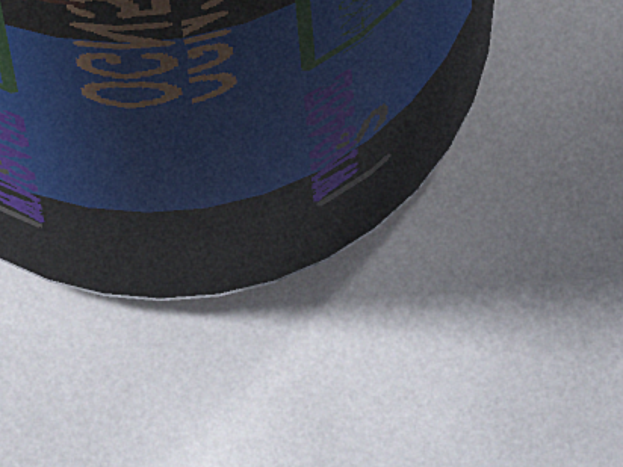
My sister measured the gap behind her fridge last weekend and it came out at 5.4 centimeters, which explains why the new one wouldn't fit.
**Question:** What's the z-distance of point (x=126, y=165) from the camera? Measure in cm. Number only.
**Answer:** 63

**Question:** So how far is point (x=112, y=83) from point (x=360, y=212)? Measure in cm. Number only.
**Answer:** 6

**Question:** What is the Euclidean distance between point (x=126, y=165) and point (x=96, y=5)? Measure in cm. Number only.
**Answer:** 4

